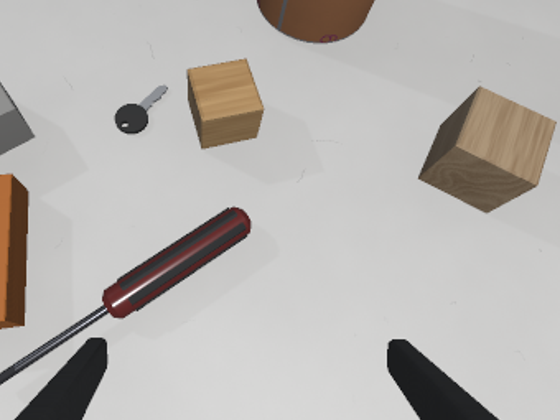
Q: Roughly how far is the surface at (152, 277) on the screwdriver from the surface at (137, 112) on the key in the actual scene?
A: Close to 97 mm.
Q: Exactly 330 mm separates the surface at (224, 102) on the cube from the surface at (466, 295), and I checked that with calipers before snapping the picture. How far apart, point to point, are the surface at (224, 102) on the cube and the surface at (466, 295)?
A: 330 mm
